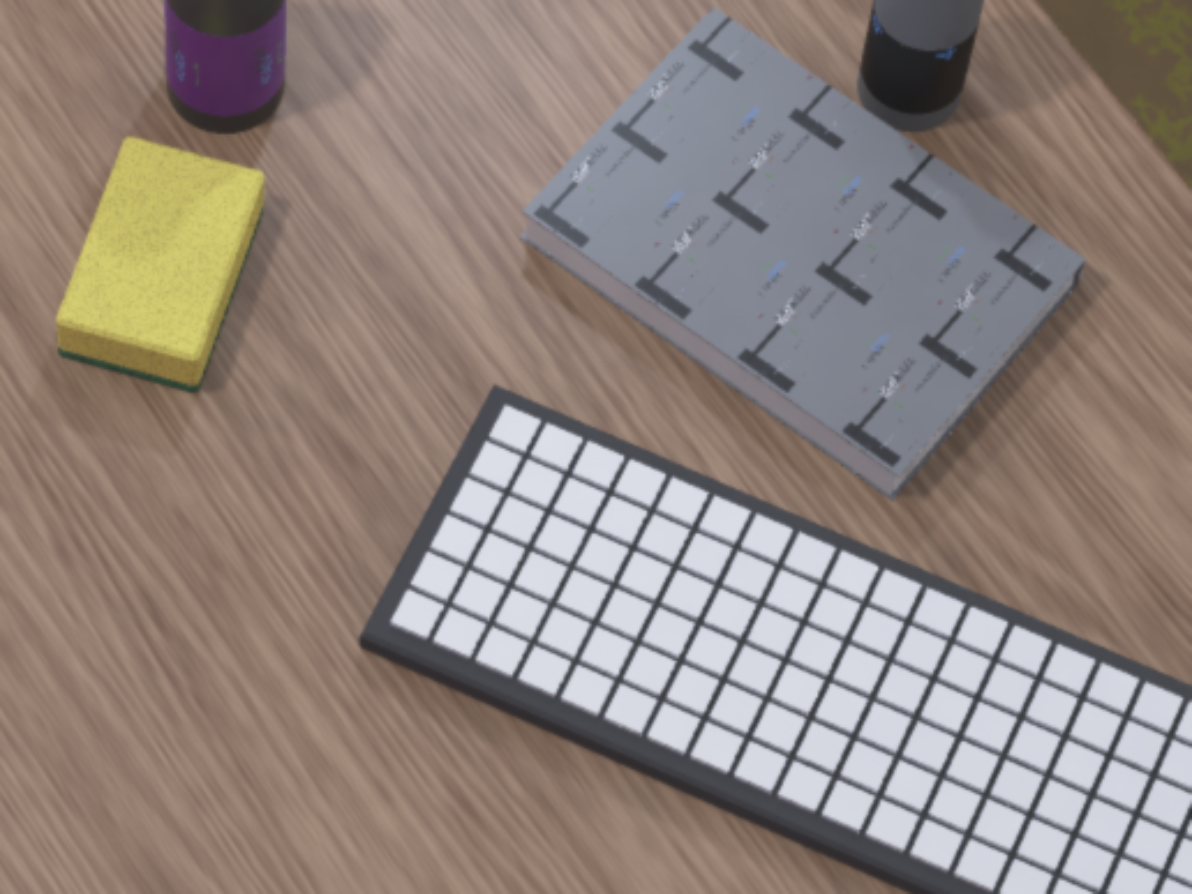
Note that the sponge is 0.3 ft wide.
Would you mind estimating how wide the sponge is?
0.3 ft
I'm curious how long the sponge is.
0.5 ft
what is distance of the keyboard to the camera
9.3 ft
